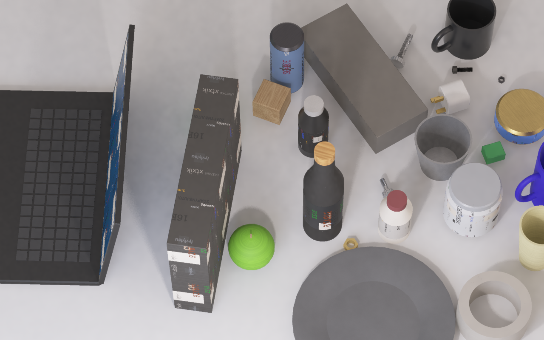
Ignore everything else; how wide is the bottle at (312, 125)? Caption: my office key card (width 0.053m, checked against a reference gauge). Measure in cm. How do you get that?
Depth ≈ 294.6 cm
Edges: (298, 126), (328, 126)
Apparent span = 328 − 298 = 30 px
Focal length ≈ 1950 px
Real span = depth × apparent span ÷ focal length = 294.6 × 30 ÷ 1950 = 4.5 cm
